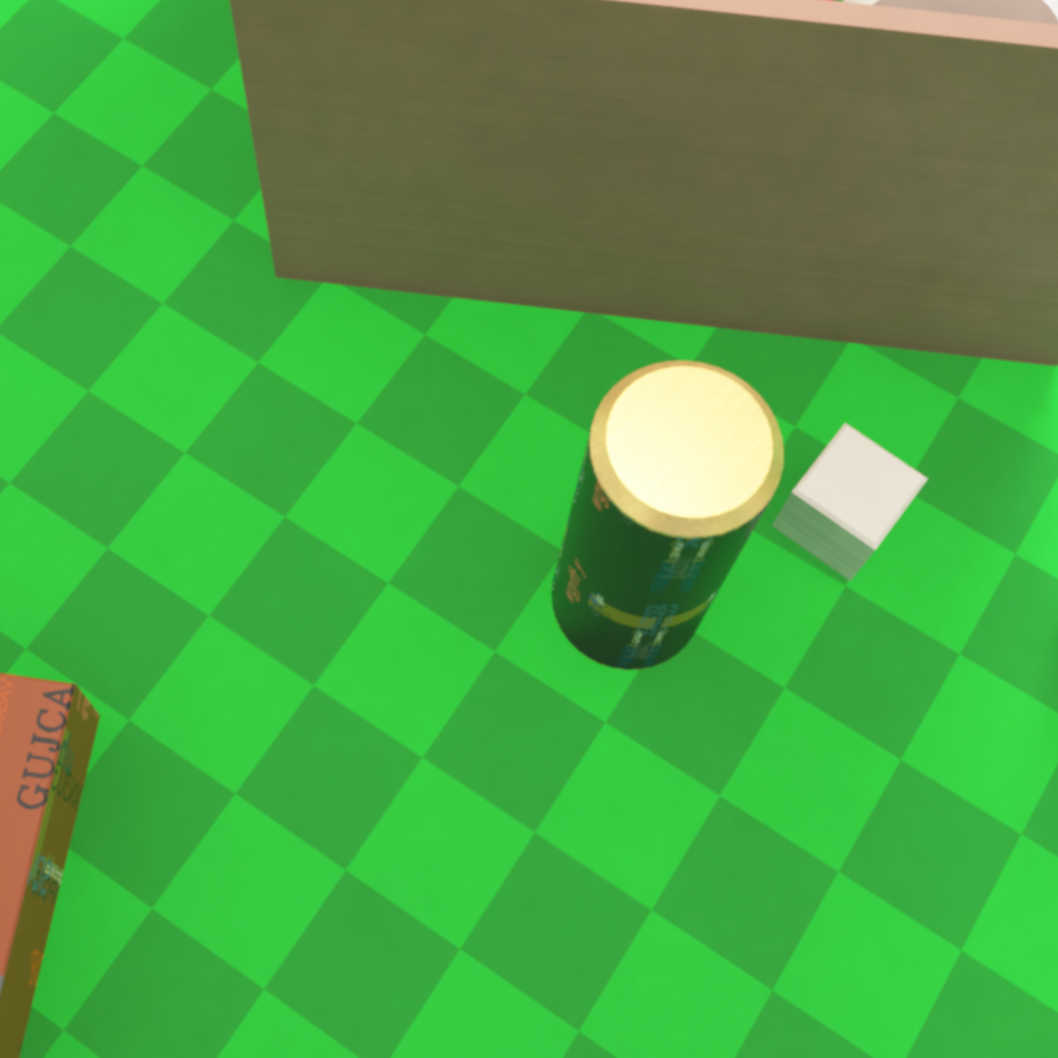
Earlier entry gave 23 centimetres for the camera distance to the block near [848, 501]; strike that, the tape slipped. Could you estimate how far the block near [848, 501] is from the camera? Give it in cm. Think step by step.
True span ≈ 3.3 cm
Endpoints: (807, 471), (888, 530)
Apparent span = sqrt((888 - 807)^2 + (530 - 471)^2) = 100 px
Focal length ≈ 1490 px
Depth = focal length * true span / apparent span = 1490 * 3.3 / 100 = 49.2 cm
